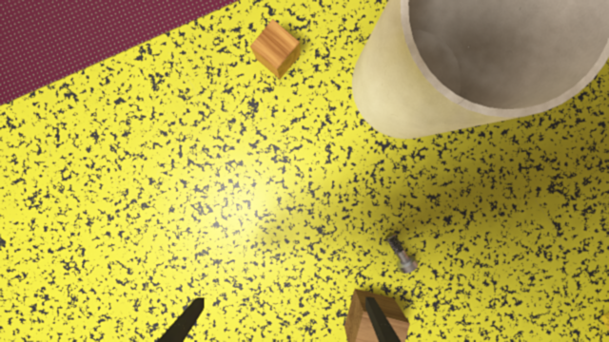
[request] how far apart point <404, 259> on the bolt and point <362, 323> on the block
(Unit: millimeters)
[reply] 54 mm
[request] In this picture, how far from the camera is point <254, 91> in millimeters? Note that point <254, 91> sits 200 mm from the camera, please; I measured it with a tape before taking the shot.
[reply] 200 mm
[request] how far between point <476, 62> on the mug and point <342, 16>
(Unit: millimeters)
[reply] 100 mm
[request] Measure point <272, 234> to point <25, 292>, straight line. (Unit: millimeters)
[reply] 200 mm
